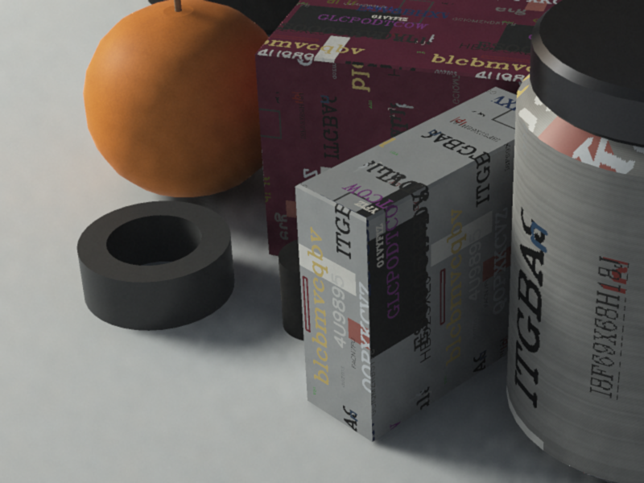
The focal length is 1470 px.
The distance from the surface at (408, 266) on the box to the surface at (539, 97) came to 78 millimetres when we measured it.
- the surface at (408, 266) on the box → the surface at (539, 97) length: 78 millimetres.
